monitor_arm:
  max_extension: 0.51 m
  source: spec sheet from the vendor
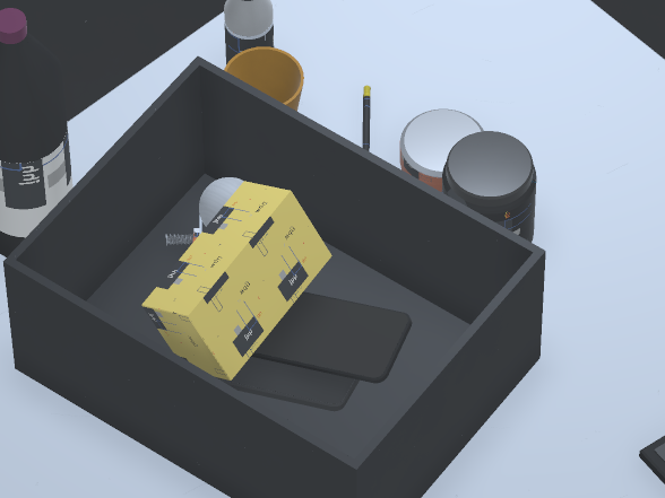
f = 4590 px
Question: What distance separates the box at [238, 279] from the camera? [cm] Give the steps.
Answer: Actual size: about 10.7 cm
Opposite edges: (194, 240), (284, 314)
Size in pixels = sqrt((284 - 194)^2 + (314 - 240)^2) = 117 px
Depth = focal length * actual size / size in pixels = 4590 * 10.7 / 117 = 419.8 cm
